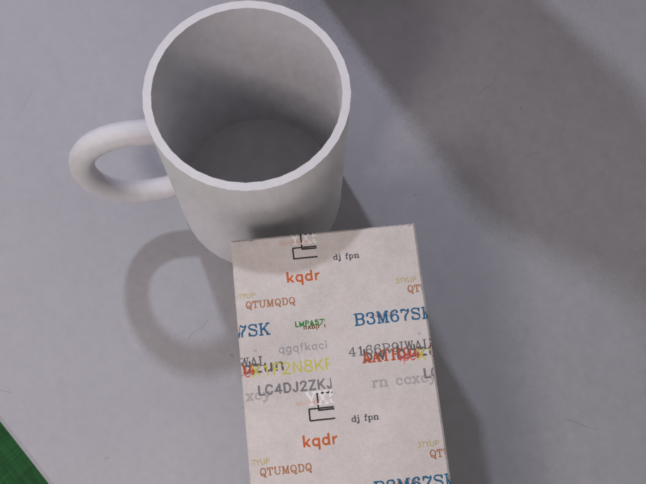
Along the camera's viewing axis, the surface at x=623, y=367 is 0.41 metres out.
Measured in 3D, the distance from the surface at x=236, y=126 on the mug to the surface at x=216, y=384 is 0.12 metres.
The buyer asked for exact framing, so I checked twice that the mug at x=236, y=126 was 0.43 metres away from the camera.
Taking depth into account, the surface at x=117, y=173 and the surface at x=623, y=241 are 0.24 metres apart.
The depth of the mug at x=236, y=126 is 0.43 metres.
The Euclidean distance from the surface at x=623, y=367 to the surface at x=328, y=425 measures 0.16 metres.
